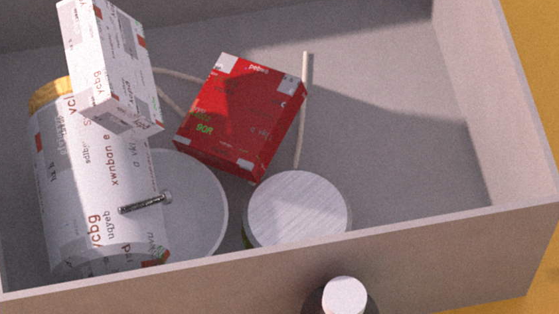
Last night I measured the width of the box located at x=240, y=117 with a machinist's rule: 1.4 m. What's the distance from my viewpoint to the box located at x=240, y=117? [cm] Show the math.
1.4 m can't be right, so I'll go by the picture.
Physical size ≈ 7.7 cm
Edge pixels: (199, 92), (282, 138)
Size in pixels = √((282 - 199)² + (138 - 92)²) = 95 px
Focal length ≈ 1720 px
Depth = focal length × physical size / size in pixels = 1720 × 7.7 / 95 = 139.4 cm
